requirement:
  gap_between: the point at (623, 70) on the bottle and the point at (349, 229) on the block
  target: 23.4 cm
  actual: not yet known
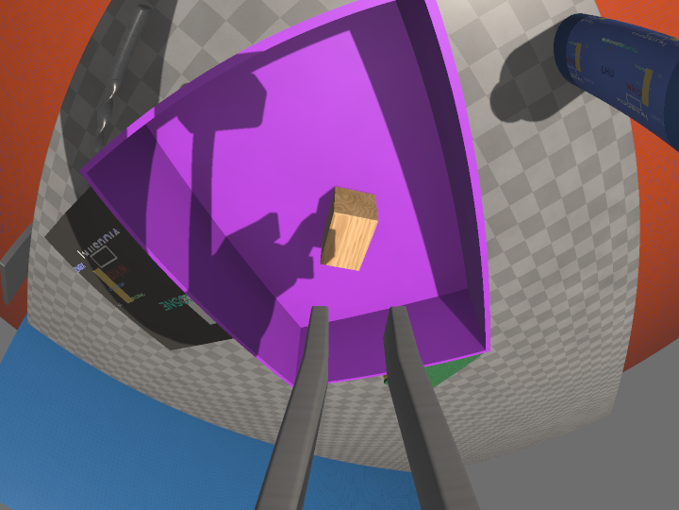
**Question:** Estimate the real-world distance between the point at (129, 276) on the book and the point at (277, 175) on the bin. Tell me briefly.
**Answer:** That's roughly 17.5 cm.

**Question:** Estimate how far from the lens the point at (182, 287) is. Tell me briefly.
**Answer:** Depth: 19.1 cm.

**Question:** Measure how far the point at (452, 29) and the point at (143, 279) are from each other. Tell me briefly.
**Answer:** Close to 30.8 cm.

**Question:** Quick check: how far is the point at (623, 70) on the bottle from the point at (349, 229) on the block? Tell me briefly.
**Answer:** It comes to 18.5 cm.

